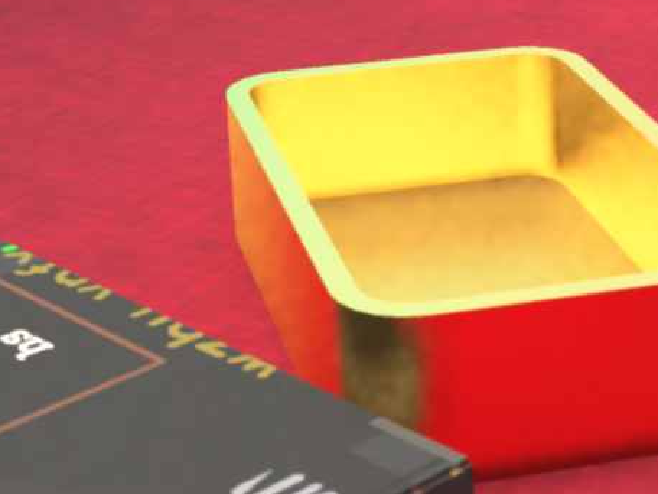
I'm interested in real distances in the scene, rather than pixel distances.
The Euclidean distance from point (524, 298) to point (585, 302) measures 0.01 meters.
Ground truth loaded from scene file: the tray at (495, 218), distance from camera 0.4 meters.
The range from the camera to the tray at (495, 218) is 0.4 meters.
